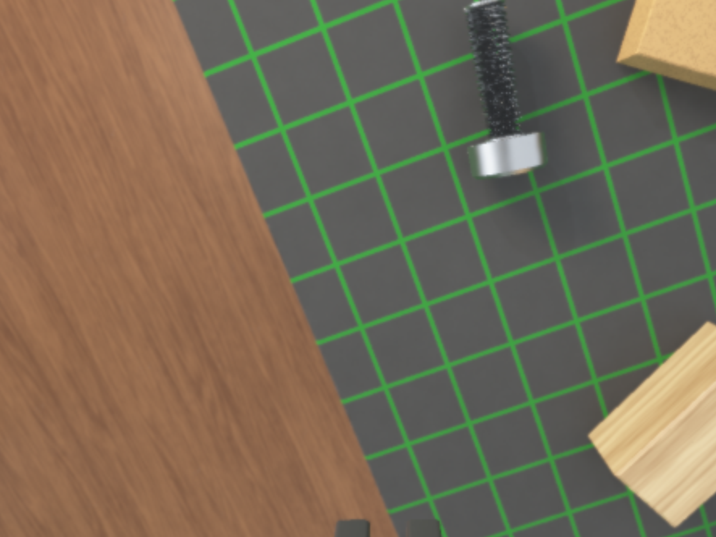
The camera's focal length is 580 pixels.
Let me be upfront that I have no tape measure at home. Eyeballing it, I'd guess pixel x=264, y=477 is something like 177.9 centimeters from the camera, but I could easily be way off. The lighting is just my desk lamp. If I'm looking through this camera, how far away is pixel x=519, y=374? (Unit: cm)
33 centimeters
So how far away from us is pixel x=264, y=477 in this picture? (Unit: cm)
128.4 centimeters
